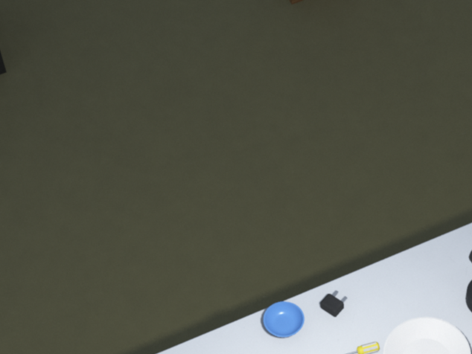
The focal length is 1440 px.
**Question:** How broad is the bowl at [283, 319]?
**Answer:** 0.08 meters

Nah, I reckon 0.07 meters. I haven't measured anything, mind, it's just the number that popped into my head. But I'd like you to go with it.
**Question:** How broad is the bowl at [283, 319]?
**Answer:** 0.08 meters

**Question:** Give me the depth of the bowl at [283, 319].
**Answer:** 2.81 meters

